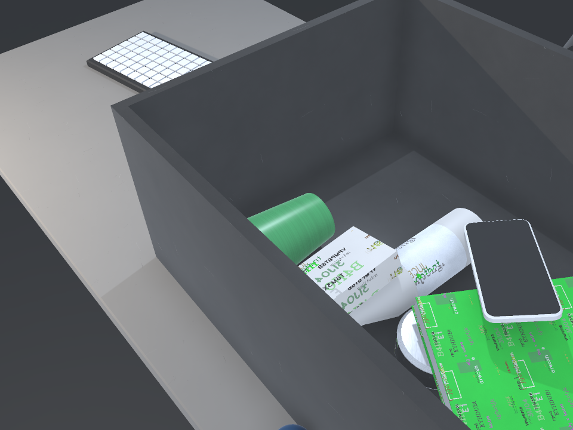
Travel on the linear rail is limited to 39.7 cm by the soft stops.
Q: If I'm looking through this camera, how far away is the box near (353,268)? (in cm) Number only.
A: 59.9
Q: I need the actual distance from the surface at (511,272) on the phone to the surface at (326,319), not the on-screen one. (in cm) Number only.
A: 27
